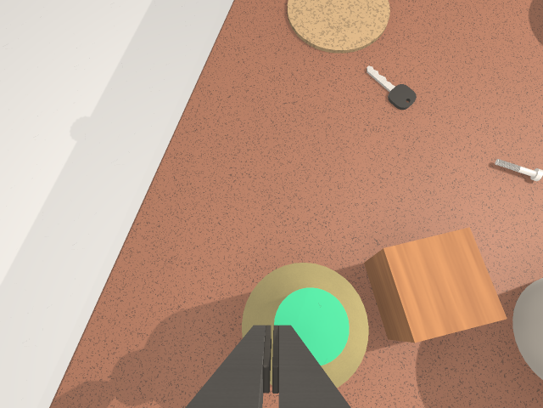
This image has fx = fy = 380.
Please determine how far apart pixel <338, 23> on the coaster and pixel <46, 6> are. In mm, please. 1544
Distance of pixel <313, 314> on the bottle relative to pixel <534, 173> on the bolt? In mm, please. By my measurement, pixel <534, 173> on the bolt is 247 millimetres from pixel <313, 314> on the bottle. 247
